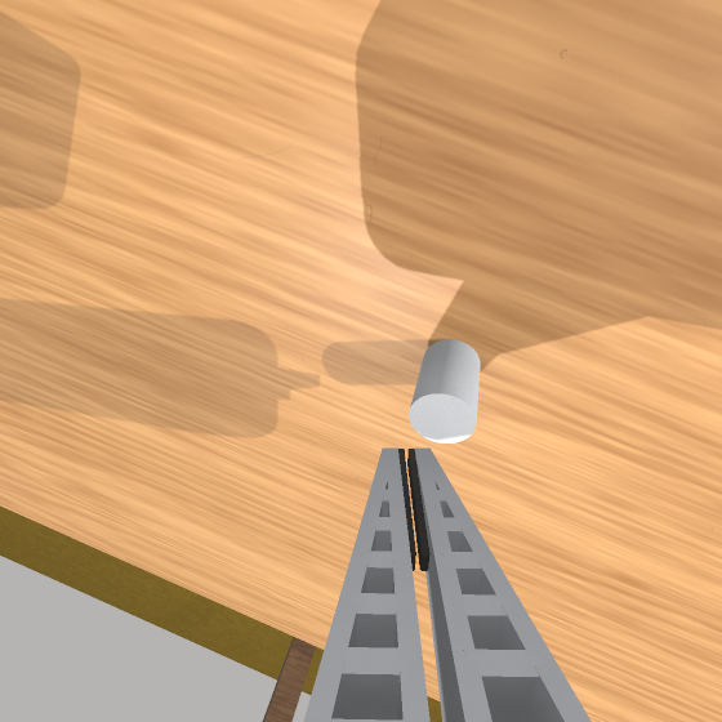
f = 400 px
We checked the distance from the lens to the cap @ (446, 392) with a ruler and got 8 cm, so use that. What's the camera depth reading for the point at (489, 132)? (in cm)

approx. 7 centimetres

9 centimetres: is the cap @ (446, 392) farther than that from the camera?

nope

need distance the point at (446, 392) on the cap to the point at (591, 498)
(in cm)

approx. 6.6 centimetres

